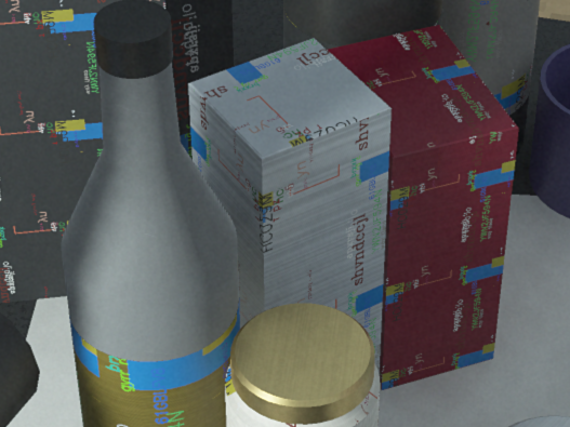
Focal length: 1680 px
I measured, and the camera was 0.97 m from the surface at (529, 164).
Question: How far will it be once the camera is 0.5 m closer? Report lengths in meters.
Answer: 0.47 m

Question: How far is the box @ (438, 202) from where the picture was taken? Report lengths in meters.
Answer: 0.765 m

